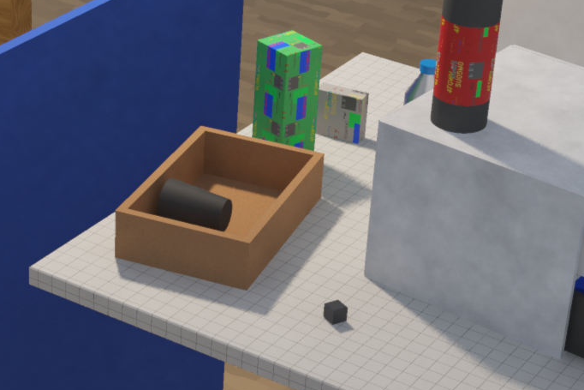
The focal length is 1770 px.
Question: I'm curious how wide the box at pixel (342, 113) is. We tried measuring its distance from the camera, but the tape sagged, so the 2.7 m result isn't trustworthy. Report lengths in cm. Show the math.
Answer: Depth ≈ 282.2 cm
Opposite edges: (318, 107), (365, 119)
Apparent size = sqrt((365 - 318)^2 + (119 - 107)^2) = 49 px
Actual size = depth * apparent size / focal length = 282.2 * 49 / 1770 = 7.8 cm
